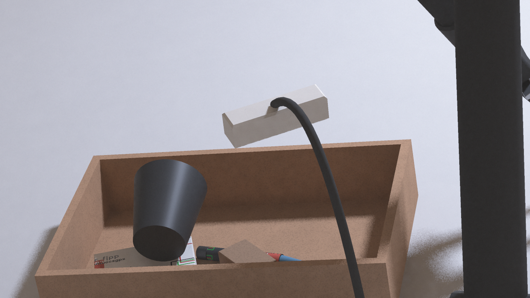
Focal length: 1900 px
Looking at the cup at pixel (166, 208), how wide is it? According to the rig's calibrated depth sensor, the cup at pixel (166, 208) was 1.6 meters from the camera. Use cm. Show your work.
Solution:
Distance = 160.0 cm (given)
Edges: (133, 209), (199, 211)
Size in the image = sqrt((199 - 133)^2 + (211 - 209)^2) = 66 px
Actual size = distance * size in the image / focal length = 160.0 * 66 / 1900 = 5.6 cm
